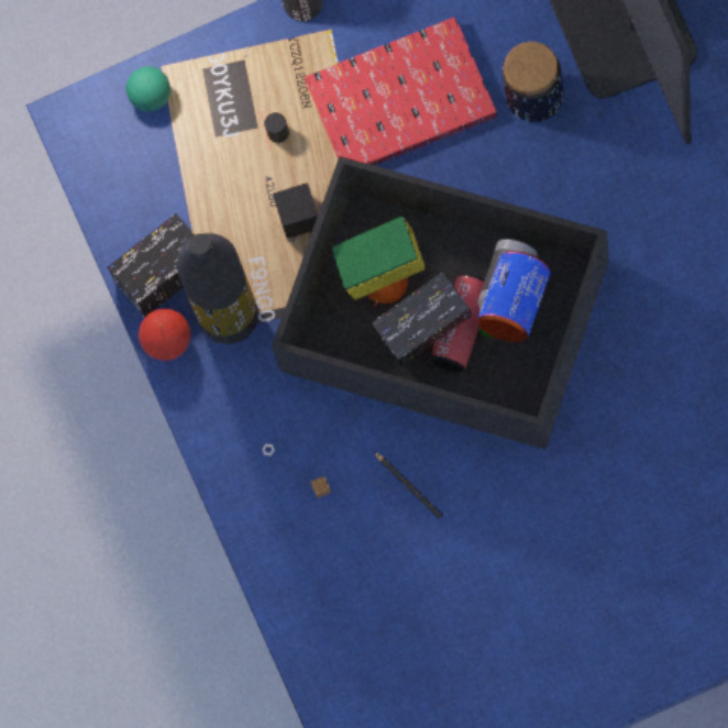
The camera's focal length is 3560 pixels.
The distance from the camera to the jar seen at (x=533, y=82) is 5.11 m.
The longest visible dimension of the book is 0.24 m.
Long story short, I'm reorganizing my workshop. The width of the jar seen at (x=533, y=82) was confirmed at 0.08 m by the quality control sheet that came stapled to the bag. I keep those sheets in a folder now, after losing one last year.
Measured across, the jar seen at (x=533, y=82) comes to 0.08 m.
